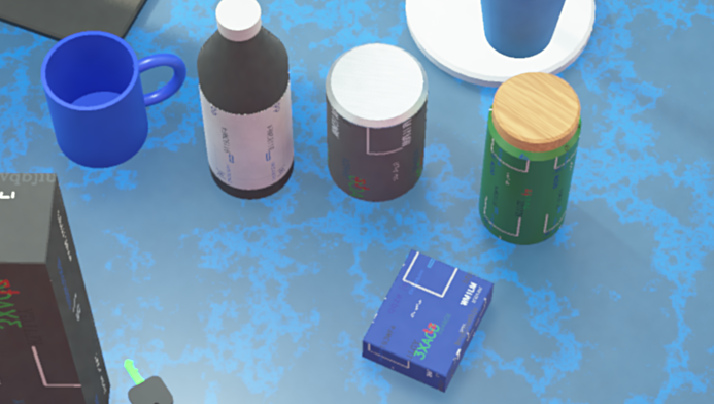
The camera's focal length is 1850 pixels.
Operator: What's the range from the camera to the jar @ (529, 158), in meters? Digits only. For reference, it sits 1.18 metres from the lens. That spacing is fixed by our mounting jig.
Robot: 1.18
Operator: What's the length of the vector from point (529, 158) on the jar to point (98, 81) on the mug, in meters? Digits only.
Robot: 0.34
